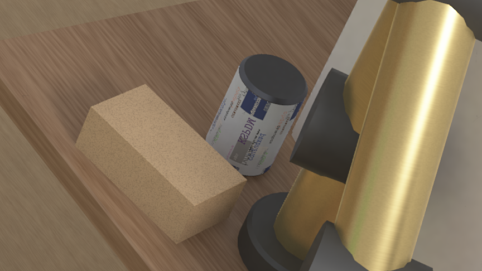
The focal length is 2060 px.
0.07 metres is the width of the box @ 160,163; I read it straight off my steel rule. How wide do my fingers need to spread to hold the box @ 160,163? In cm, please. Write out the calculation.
Real span = 7.0 cm (your figure)
Answer: 7.0 cm
